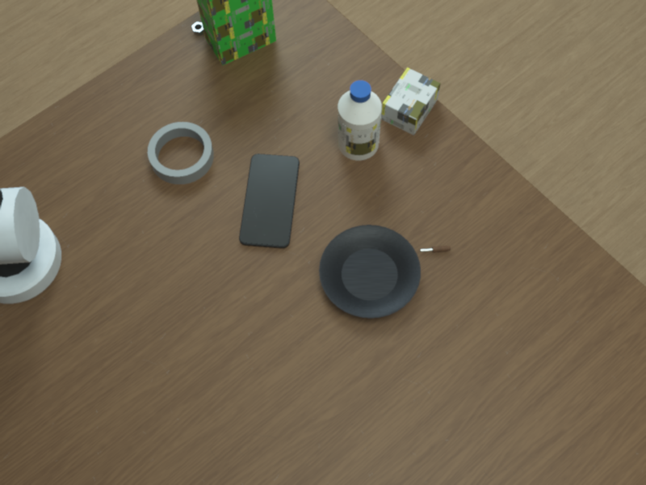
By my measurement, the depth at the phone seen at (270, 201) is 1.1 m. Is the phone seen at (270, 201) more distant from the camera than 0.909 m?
Yes.
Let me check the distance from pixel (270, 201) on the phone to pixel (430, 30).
1.282 m.
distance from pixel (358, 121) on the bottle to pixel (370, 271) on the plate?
0.193 m.
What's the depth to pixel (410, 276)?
1.044 m.
